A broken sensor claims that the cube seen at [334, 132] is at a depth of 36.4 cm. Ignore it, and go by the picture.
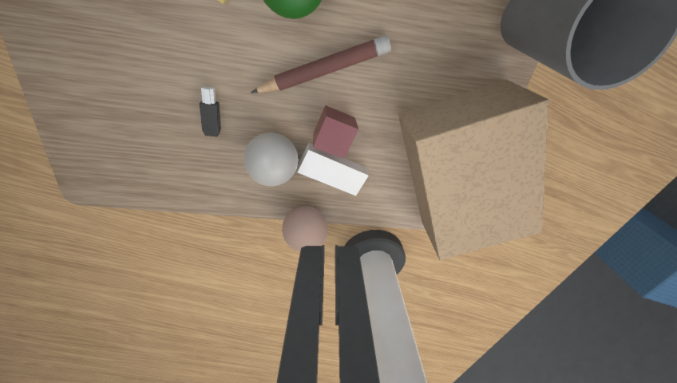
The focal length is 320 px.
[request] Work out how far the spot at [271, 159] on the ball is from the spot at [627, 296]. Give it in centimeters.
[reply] approx. 244.6 cm
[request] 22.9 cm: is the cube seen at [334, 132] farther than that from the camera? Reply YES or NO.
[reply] YES
